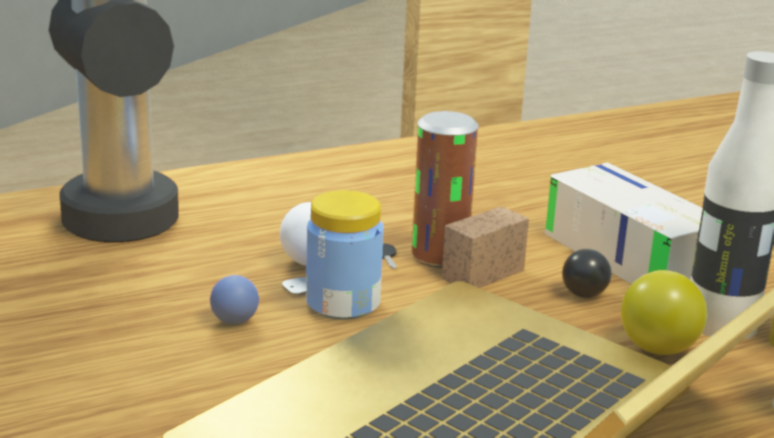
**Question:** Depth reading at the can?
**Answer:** Approximately 1035 millimeters.

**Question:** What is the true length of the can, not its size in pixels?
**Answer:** It measures roughly 139 millimeters.

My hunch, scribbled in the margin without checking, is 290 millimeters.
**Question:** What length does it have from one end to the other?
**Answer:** Roughly 139 millimeters.

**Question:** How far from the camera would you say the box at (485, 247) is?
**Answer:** Its depth is about 1025 millimeters.

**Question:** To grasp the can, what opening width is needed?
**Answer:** 52 millimeters or so.

